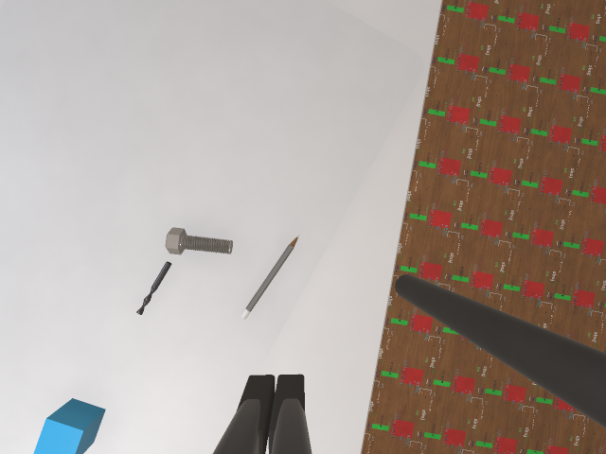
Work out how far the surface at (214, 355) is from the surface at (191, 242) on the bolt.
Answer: ~130 mm.
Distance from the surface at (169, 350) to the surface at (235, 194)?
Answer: ~190 mm.
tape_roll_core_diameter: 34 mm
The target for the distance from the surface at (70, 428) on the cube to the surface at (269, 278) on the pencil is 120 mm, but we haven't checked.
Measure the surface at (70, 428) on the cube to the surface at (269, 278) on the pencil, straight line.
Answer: ~244 mm.
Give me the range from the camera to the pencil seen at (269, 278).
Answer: ~362 mm.
